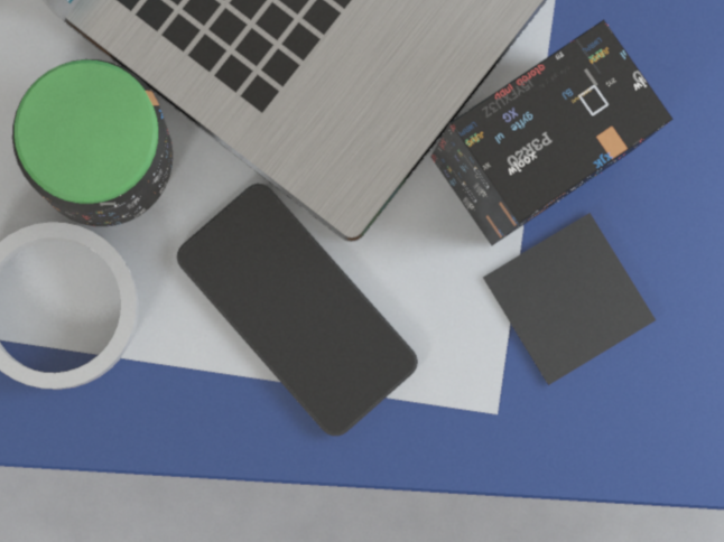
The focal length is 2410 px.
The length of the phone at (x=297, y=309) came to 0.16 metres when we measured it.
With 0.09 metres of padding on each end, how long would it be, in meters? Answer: 0.34 metres
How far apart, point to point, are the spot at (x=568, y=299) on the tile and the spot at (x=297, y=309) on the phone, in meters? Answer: 0.18 metres
